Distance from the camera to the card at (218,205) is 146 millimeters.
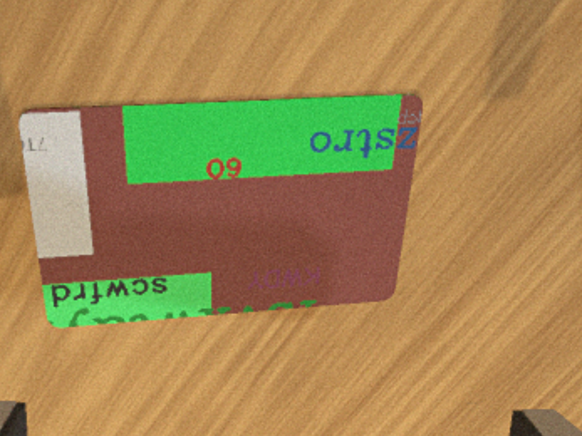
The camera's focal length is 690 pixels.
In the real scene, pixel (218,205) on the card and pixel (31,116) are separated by 42 millimeters, point to point.
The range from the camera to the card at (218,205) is 146 millimeters.
